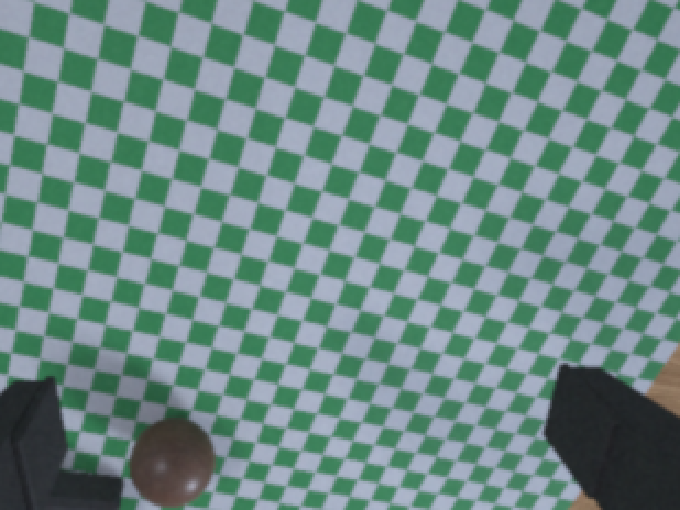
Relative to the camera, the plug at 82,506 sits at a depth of 24.9 centimetres.
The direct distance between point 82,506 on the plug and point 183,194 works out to 15.8 centimetres.
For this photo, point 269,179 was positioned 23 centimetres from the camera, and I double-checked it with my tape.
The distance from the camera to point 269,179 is 23 centimetres.
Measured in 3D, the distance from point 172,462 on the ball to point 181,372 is 4.2 centimetres.
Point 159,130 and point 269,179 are 4.9 centimetres apart.
